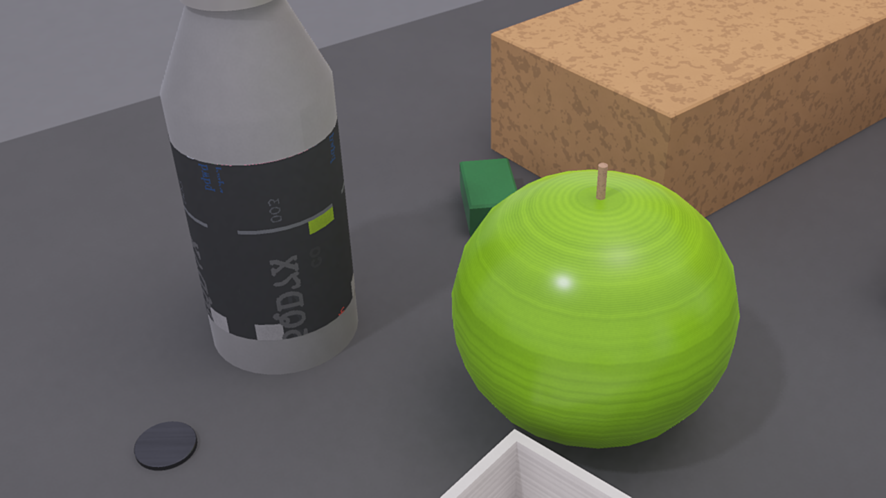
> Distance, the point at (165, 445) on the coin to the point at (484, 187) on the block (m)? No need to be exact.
0.16 m
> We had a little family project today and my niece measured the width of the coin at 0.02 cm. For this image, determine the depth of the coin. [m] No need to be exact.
0.3 m
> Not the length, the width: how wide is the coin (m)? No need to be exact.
Roughly 0.02 m. The 0.02 cm figure must have the wrong number or unit.
